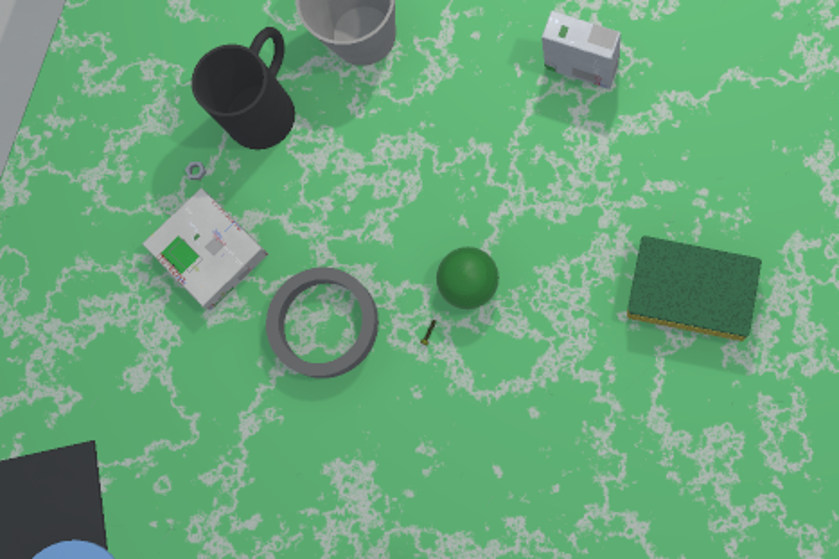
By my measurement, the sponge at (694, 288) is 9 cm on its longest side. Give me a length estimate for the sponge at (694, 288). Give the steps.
Real size ≈ 9.0 cm (your figure)
No estimate is needed, so the answer is 9.0 cm.
